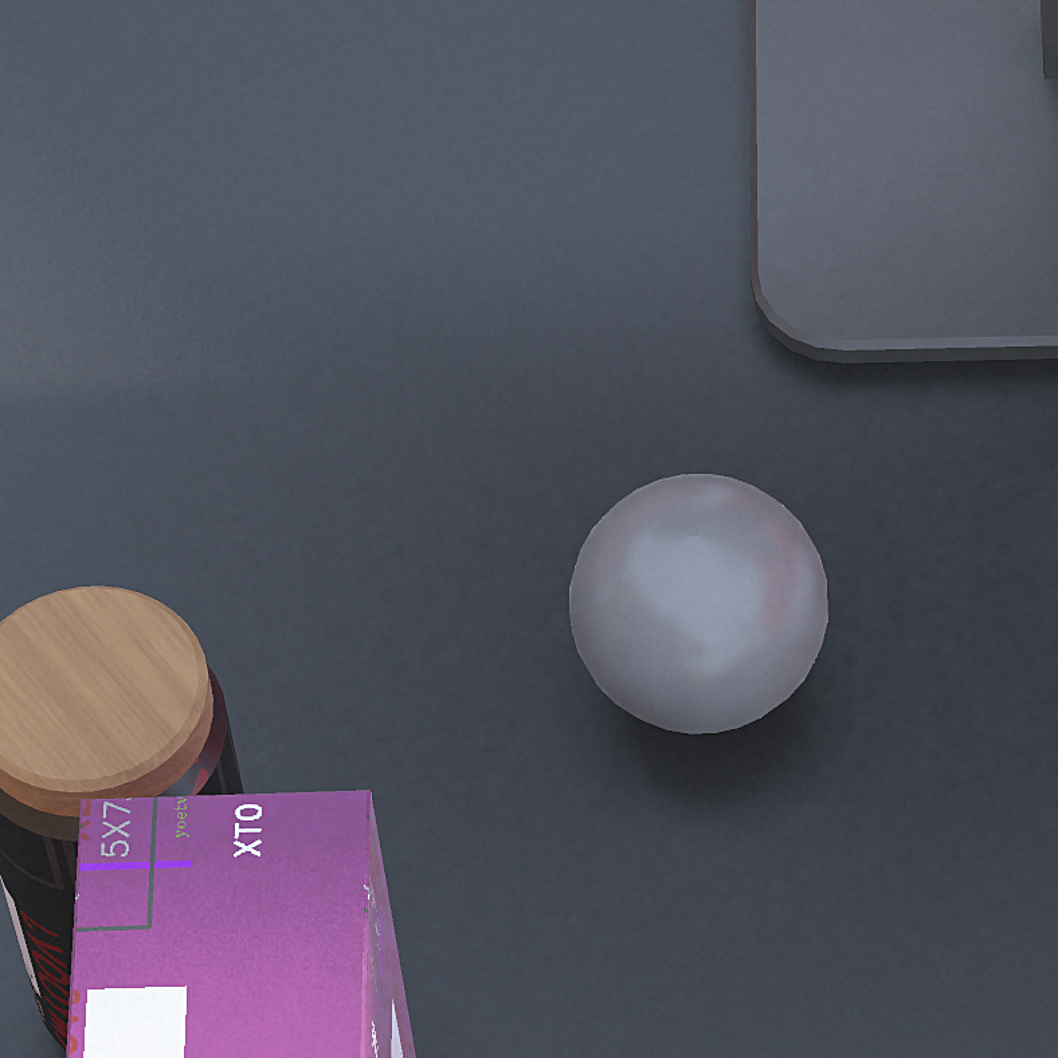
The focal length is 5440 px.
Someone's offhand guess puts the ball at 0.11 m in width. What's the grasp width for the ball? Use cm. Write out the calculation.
Distance ≈ 138.5 cm
Opposite edges: (607, 694), (790, 511)
Span in the image = √((790 - 607)² + (694 - 511)²) = 259 px
Physical span = distance × span in the image / focal length = 138.5 × 259 / 5440 = 6.6 cm
